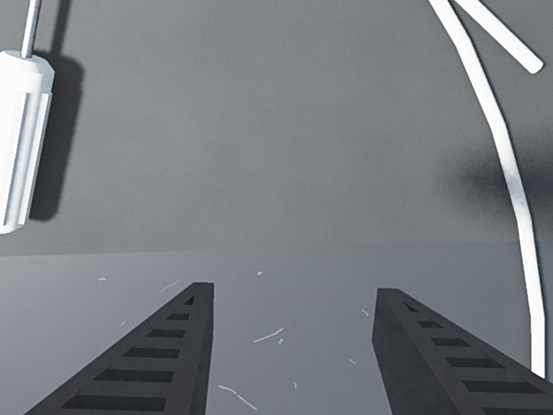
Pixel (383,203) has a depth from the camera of 9.2 in.
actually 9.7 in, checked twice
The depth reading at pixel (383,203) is 9.7 in.
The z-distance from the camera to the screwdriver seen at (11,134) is 8.3 in.
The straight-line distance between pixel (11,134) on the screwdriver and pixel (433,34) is 6.4 in.
